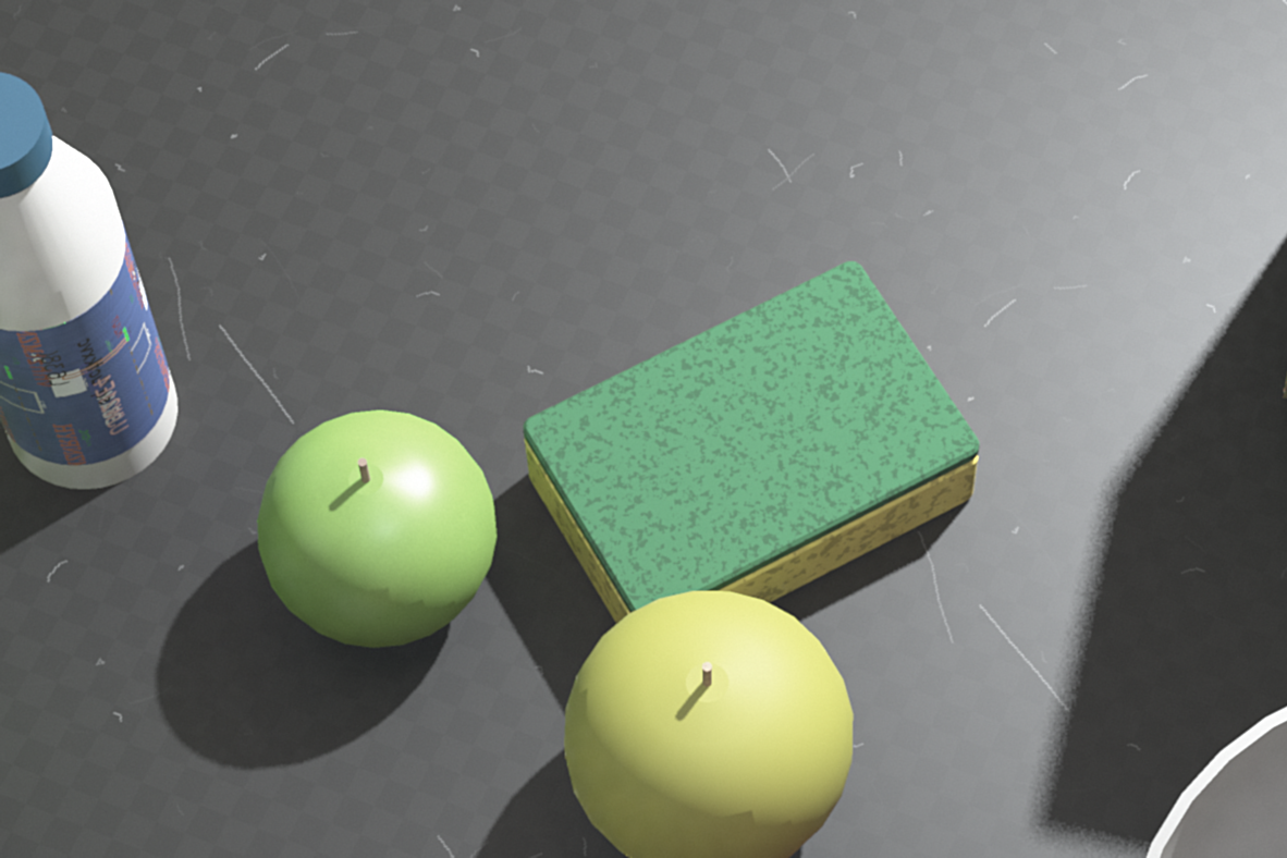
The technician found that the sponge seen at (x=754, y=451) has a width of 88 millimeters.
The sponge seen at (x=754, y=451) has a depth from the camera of 1076 millimeters.
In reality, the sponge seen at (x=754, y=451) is 88 millimeters wide.
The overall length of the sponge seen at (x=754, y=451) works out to 130 millimeters.
